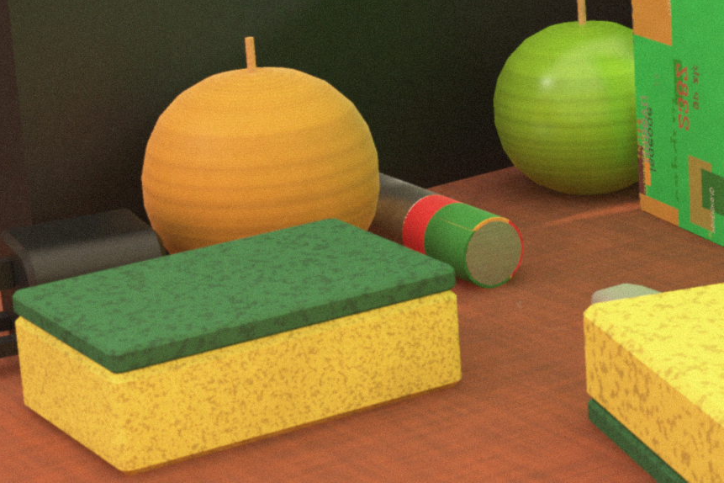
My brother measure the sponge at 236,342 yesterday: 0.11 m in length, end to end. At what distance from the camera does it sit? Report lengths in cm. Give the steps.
Real size = 11.0 cm (from the question)
Edges: (23, 394), (455, 294)
Size in the image = √((455 - 23)² + (394 - 294)²) = 443 px
Focal length ≈ 2410 px
Depth = focal length · real size / size in the image = 2410 · 11.0 / 443 = 59.8 cm
